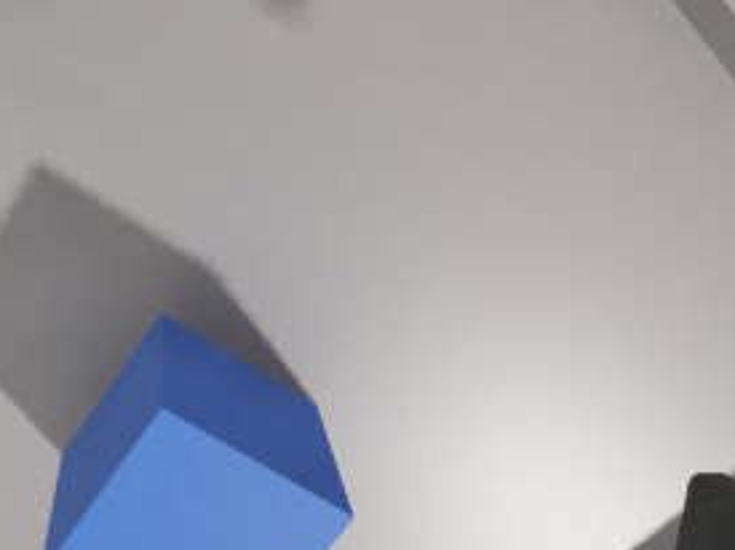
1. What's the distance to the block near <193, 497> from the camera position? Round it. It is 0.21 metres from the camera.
0.21 metres.
